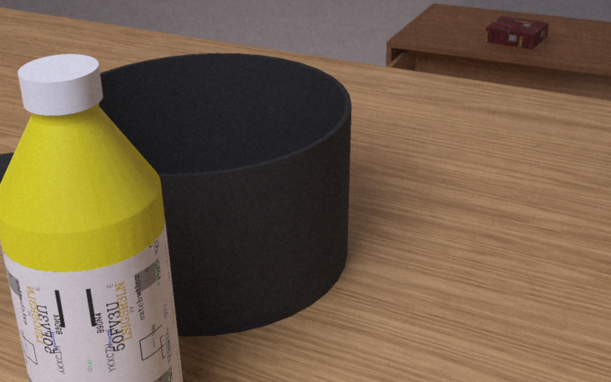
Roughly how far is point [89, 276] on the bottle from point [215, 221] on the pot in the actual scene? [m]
0.11 m
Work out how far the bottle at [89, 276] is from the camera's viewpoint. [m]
0.35 m
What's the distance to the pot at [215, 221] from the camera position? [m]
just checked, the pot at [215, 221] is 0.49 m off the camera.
0.49 m
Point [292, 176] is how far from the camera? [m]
0.5 m
